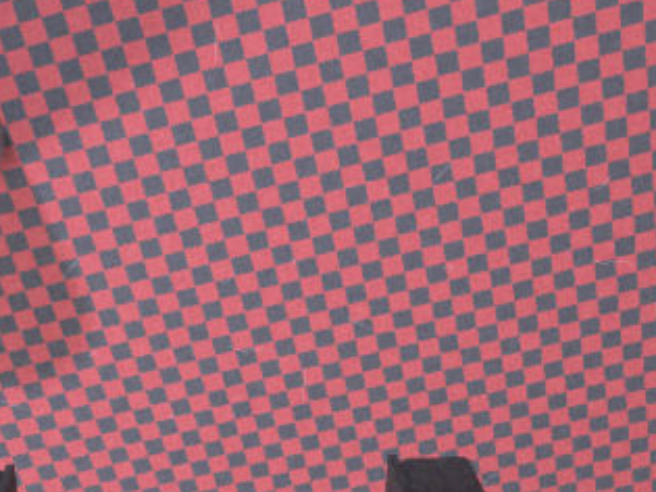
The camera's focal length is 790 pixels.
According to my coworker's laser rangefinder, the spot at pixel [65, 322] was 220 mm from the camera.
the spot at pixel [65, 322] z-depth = 220 mm
